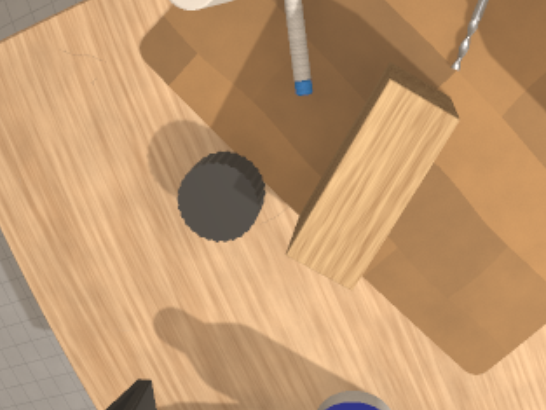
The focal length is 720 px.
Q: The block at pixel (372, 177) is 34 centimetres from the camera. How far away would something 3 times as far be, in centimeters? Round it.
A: 102 centimetres.
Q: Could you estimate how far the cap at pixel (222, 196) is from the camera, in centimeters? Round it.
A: 39 centimetres.
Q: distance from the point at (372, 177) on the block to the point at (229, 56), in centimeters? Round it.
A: 11 centimetres.
